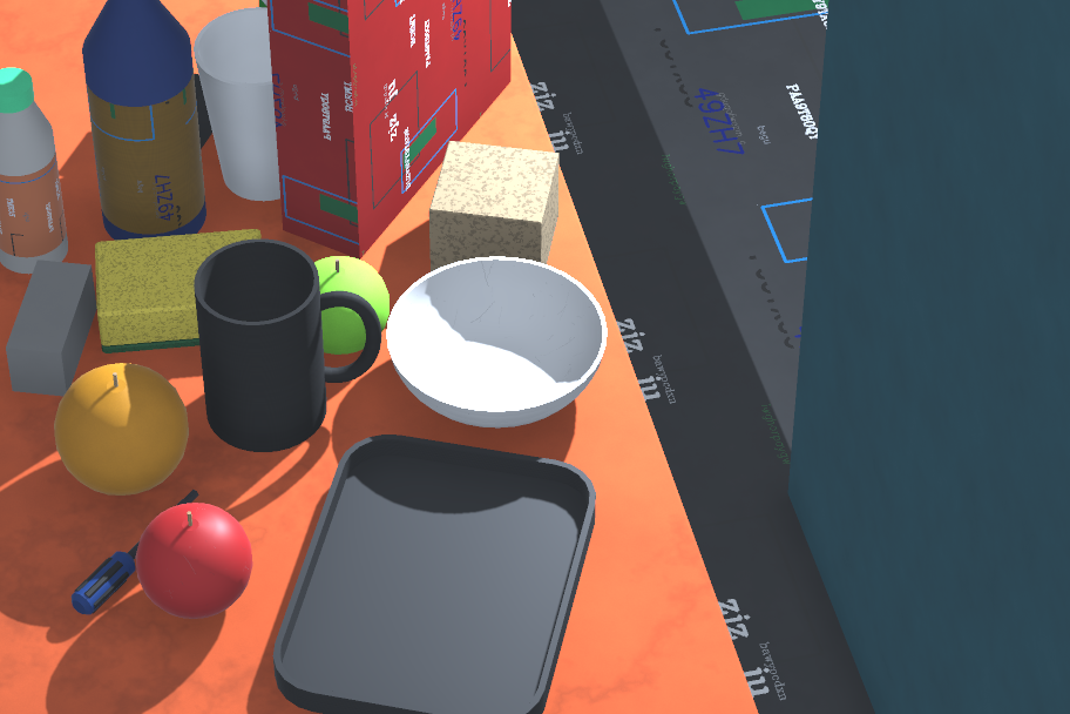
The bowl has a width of 0.14 m.
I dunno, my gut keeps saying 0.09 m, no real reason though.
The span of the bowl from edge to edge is 0.14 m.
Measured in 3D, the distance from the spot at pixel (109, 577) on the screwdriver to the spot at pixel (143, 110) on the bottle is 0.32 m.
